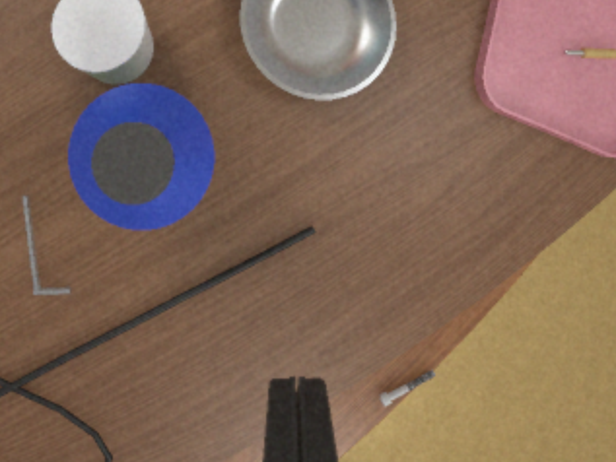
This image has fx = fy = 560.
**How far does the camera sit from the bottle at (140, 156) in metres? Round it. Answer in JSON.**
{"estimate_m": 0.19}

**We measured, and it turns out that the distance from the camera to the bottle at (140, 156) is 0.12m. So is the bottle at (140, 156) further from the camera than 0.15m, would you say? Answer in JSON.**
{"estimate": false}

